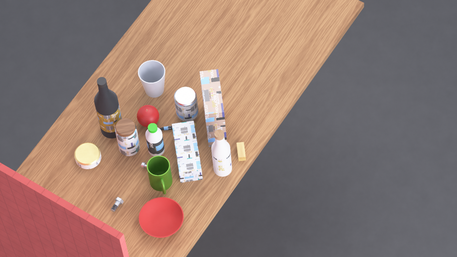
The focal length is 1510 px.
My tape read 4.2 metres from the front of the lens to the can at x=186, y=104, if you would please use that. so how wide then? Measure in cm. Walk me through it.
Distance from the camera = 420.0 cm, as given
Edge pixels: (175, 105), (197, 102)
Size in the image = √((197 − 175)² + (105 − 102)²) = 22 px
Real size = distance from the camera × size in the image / focal length = 420.0 × 22 / 1510 = 6.1 cm
